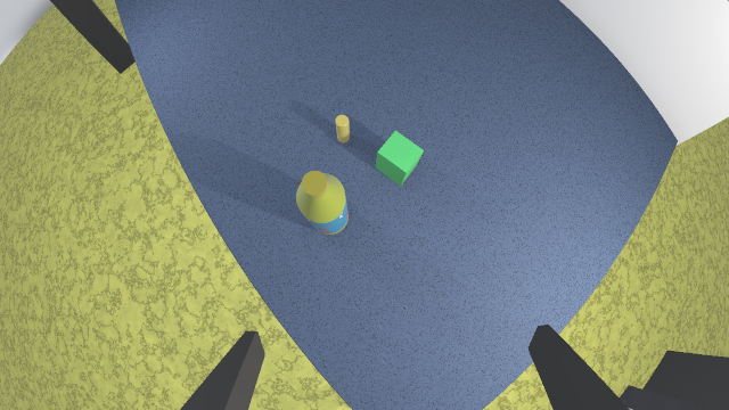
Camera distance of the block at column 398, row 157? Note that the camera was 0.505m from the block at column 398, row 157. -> 0.505m.
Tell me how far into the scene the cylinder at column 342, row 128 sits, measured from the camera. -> About 0.529m.
